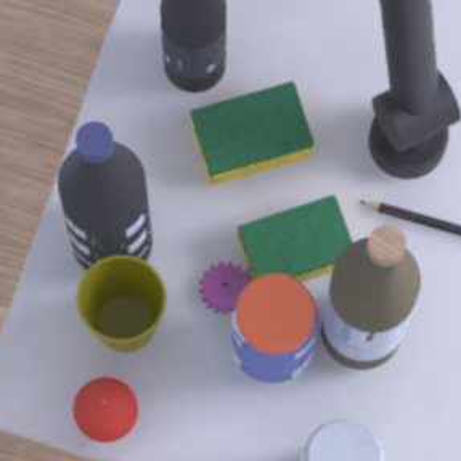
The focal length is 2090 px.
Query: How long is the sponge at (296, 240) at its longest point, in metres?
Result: 0.1 m
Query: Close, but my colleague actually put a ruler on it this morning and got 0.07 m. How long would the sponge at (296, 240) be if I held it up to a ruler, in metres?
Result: 0.07 m
